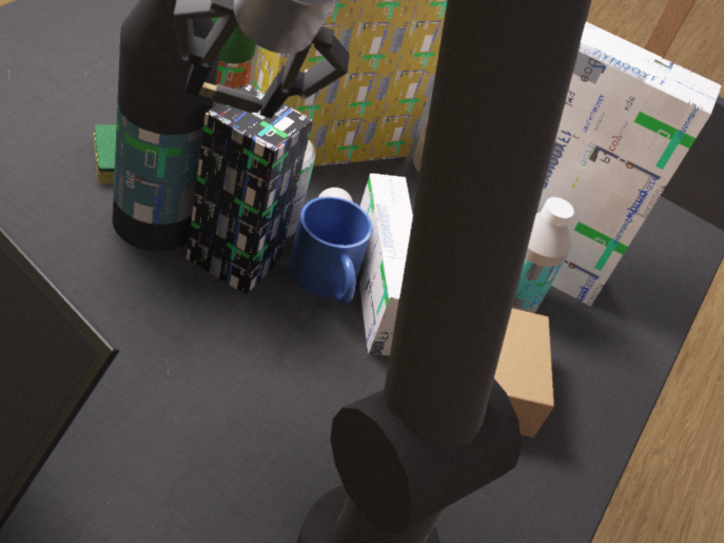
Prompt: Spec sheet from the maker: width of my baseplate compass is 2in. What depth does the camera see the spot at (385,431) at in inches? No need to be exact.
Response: 22in.

